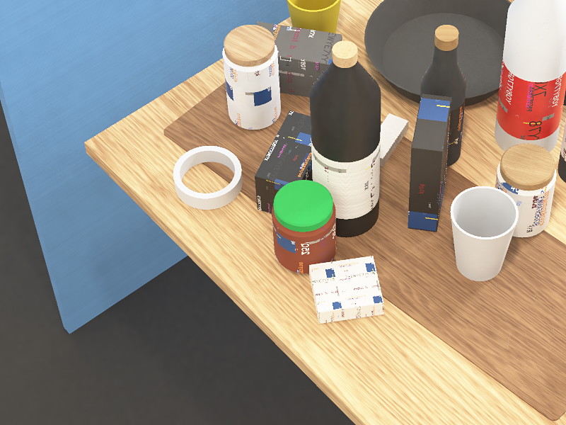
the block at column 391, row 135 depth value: 2.06 m
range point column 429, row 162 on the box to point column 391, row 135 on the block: 0.2 m
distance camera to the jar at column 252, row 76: 2.01 m
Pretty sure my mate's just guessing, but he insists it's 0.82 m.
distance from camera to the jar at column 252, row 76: 2.01 m
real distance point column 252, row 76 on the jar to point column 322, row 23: 0.18 m
